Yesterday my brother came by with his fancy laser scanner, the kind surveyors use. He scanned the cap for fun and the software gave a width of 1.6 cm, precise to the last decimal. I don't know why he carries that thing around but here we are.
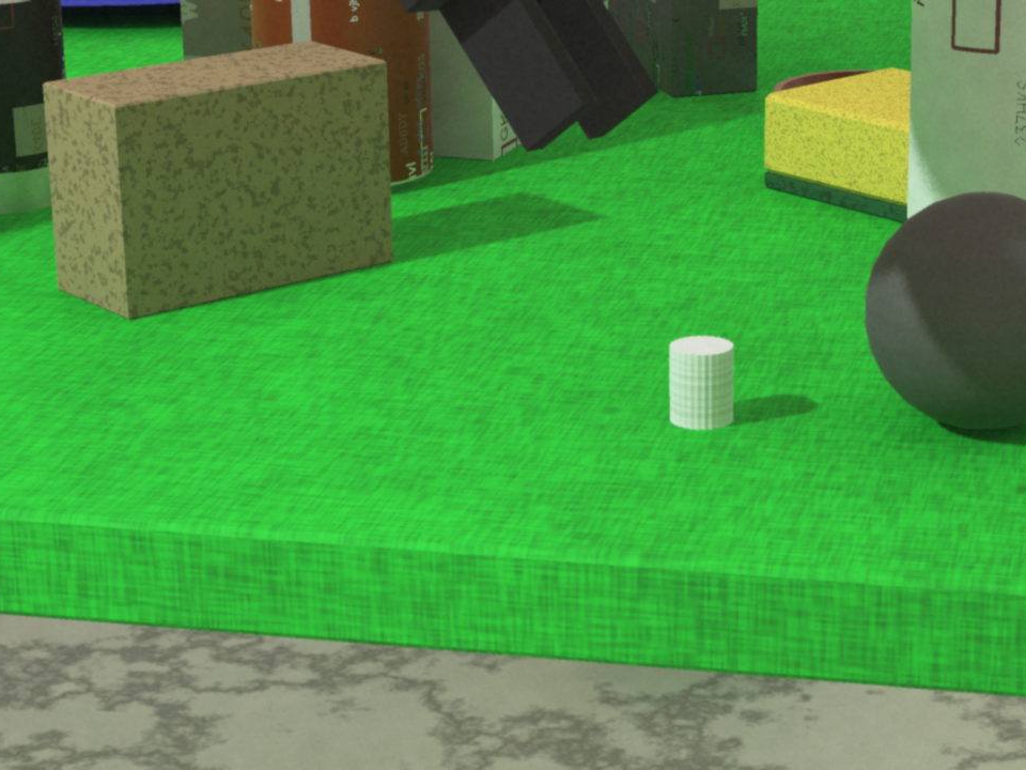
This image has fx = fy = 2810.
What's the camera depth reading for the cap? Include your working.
Actual size ≈ 1.6 cm, as given
Edge pixels: (670, 382), (732, 382)
Size in the image = 732 - 670 = 62 px
Distance from the camera = focal length · actual size / size in the image = 2810 · 1.6 / 62 = 72.5 cm
